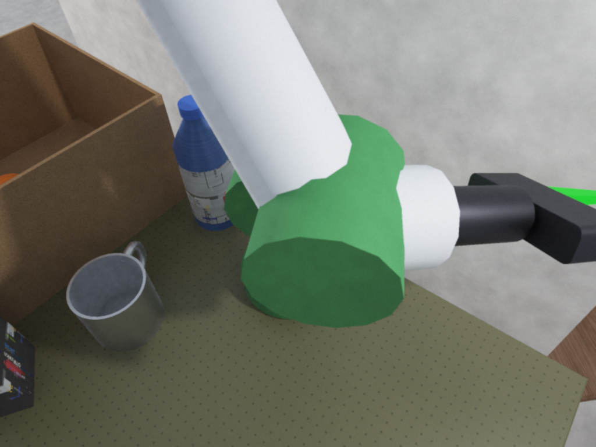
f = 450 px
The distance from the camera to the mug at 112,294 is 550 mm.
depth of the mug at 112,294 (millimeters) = 550
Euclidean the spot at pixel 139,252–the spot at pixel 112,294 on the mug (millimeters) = 61
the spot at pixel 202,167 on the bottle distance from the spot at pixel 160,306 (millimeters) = 171
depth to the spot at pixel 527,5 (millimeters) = 471
